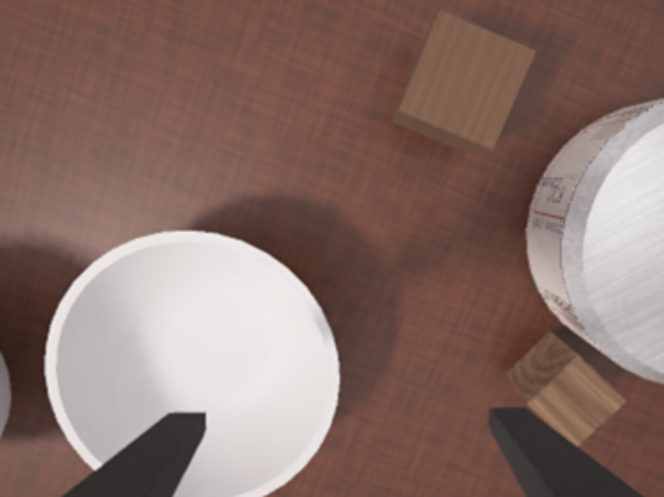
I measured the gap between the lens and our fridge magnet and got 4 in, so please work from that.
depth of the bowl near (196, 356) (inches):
7
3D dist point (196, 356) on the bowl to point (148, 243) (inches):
2
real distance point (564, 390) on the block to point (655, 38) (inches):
5
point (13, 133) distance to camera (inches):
6
